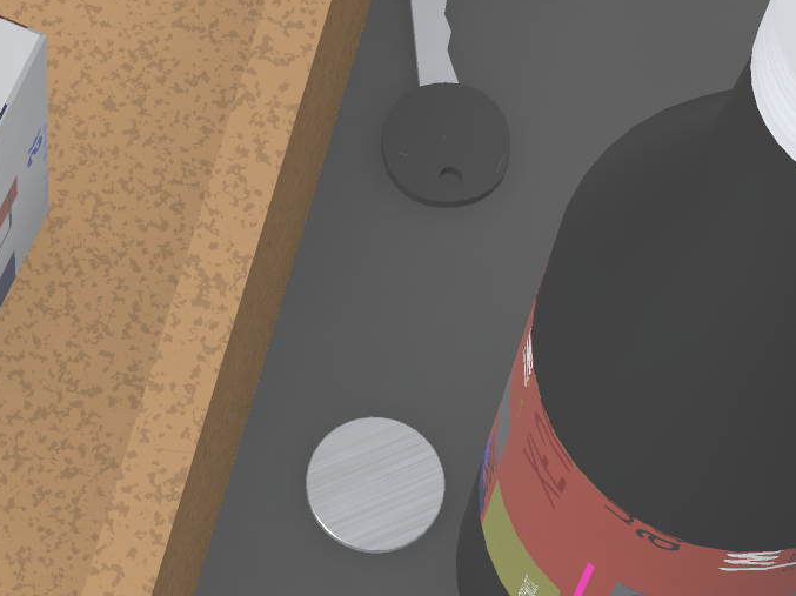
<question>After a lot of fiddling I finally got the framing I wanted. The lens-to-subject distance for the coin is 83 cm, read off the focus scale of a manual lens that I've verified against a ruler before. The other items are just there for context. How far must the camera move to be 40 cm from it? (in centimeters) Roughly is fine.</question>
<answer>43 cm.</answer>
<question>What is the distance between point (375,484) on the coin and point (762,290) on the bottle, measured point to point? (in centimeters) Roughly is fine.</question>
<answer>Roughly 23 cm.</answer>
